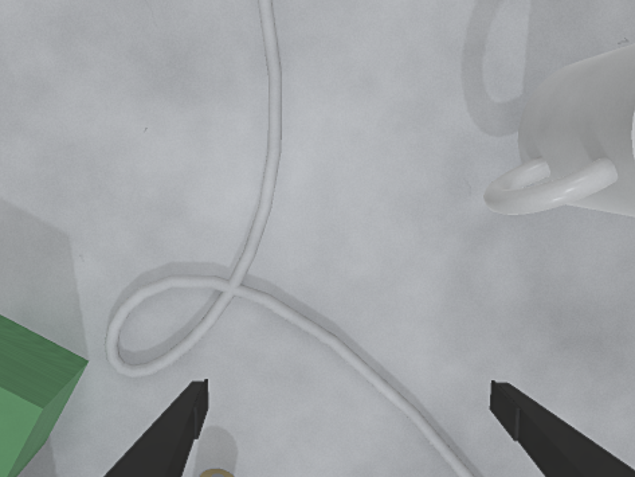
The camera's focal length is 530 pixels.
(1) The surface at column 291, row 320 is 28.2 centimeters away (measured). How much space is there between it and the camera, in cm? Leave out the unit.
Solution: 28.2
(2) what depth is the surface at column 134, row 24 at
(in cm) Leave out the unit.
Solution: 26.1
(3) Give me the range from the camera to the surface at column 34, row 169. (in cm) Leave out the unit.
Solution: 26.9
